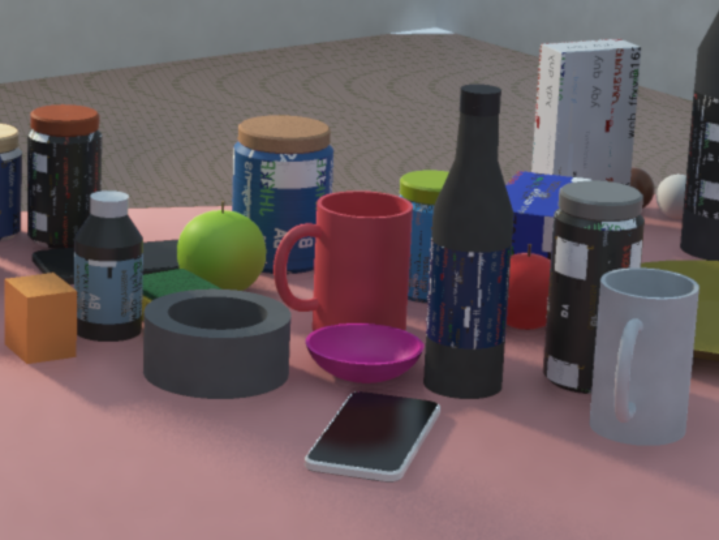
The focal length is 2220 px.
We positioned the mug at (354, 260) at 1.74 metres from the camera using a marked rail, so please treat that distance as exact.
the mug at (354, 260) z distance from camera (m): 1.74
